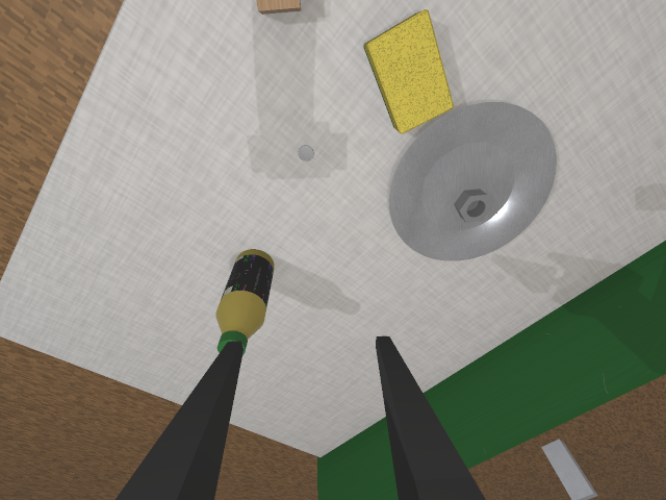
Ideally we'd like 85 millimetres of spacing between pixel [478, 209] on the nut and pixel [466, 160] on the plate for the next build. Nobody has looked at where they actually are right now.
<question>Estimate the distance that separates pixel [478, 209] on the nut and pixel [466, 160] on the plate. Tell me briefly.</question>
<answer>Around 71 millimetres.</answer>
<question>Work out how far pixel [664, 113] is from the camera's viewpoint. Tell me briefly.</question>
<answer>I'd estimate 386 millimetres.</answer>
